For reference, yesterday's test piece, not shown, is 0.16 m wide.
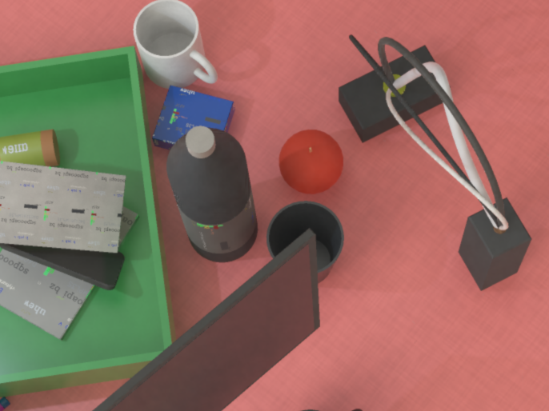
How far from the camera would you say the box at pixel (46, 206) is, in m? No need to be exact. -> 1.7 m.
